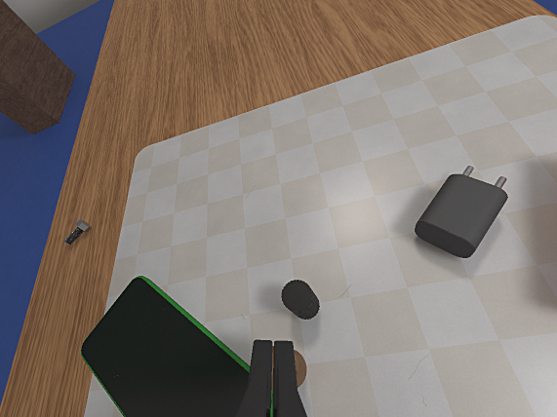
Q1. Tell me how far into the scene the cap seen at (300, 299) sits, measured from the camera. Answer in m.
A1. 0.167m.

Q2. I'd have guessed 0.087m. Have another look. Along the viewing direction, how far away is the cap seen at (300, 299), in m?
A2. 0.167m.

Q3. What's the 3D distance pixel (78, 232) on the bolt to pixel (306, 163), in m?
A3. 0.244m.

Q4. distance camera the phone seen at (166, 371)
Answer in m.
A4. 0.188m.

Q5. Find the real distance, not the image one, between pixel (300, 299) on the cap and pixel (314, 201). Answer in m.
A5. 0.091m.

